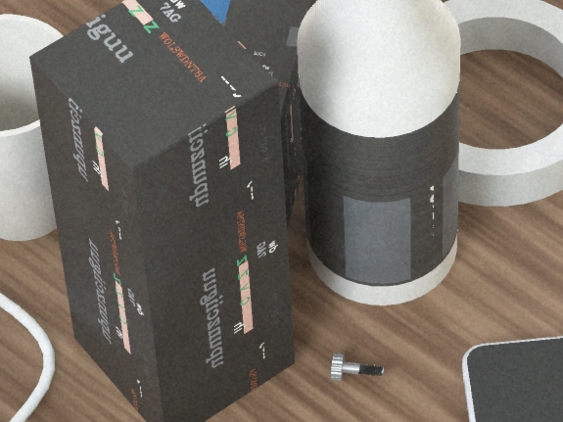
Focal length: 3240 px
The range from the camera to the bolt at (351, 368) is 5 ft.
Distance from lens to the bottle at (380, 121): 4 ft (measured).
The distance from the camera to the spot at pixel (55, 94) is 4 ft.
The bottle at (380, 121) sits 4 ft from the camera.
